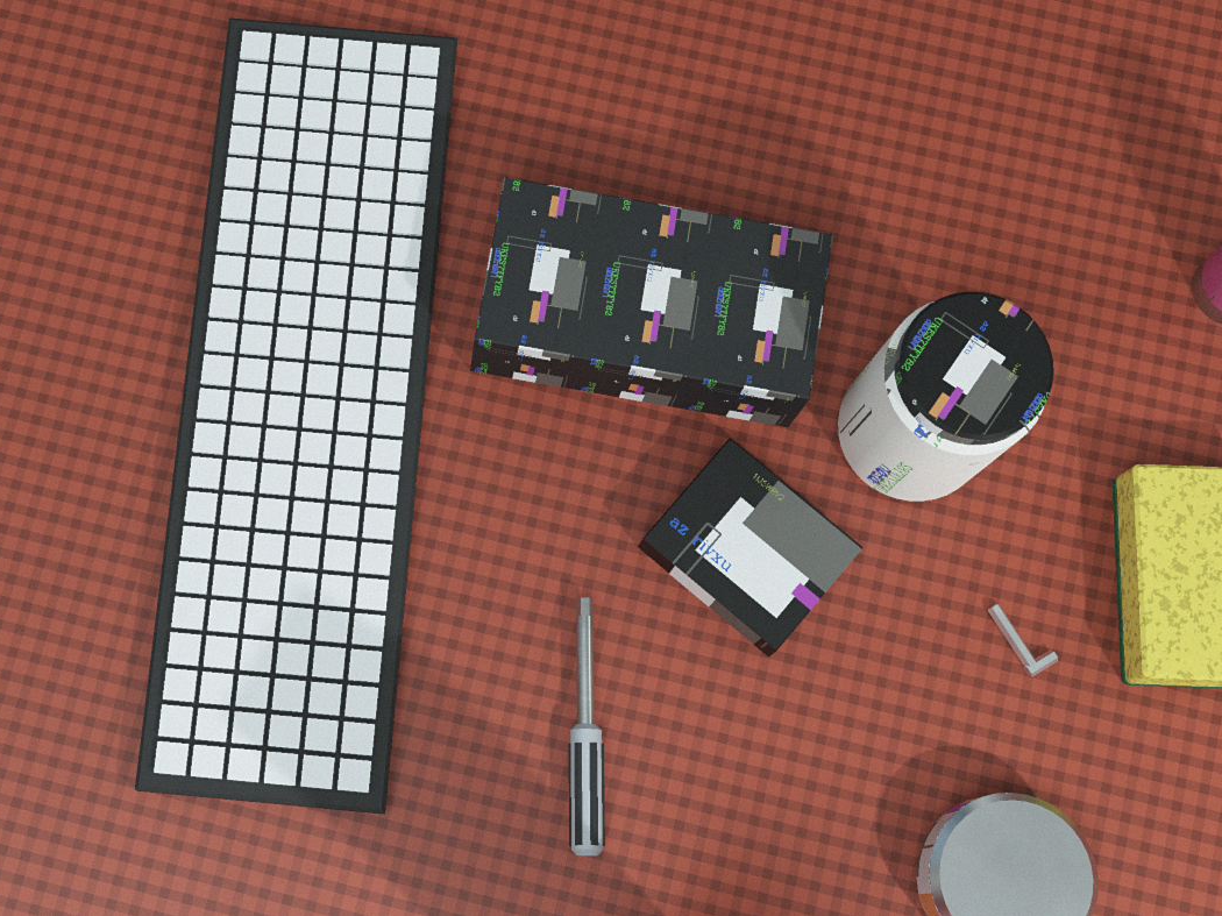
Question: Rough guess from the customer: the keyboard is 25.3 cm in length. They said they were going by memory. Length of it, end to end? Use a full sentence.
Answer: The span of the keyboard along its longest direction is 43.3 cm.

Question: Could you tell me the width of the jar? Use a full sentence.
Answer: The width of the jar is 7.7 cm.

